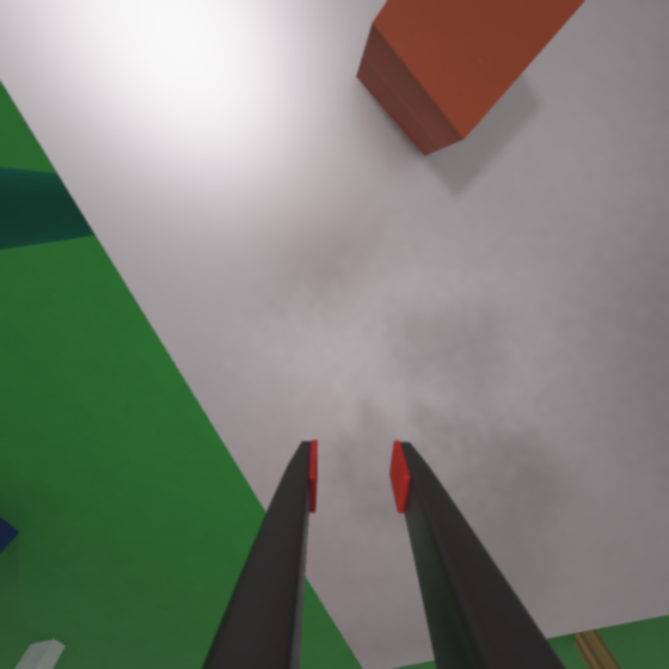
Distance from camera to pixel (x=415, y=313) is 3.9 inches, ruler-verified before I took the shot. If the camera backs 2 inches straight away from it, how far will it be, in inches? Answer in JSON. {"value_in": 5.9}
